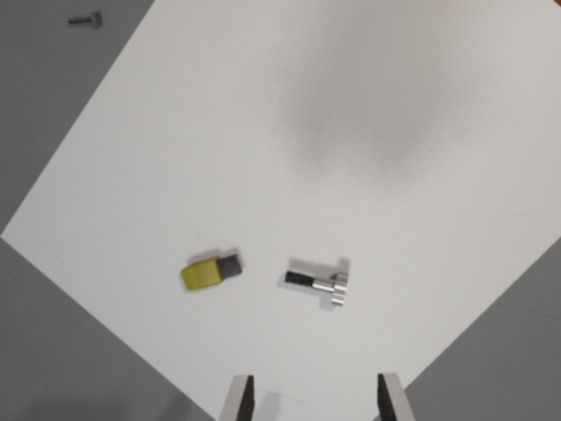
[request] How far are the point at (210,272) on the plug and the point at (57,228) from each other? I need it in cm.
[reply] 10.7 cm
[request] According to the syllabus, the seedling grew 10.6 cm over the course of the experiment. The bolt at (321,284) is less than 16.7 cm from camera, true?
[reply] Nope.
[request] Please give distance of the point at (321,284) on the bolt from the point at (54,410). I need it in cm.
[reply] It comes to 21.2 cm.
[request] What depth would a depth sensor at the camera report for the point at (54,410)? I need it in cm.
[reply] About 29.1 cm.
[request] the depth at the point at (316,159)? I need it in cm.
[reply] Estimated at 22.8 cm.
